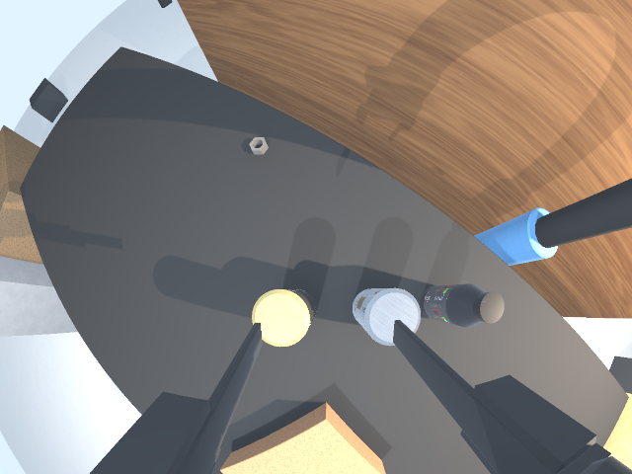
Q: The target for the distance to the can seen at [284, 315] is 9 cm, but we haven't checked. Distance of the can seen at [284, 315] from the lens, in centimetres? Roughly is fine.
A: 22 cm
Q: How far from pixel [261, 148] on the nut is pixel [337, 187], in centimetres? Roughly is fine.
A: 13 cm
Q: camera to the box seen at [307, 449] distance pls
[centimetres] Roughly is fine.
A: 26 cm
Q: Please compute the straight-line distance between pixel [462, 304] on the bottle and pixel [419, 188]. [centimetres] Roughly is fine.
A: 71 cm
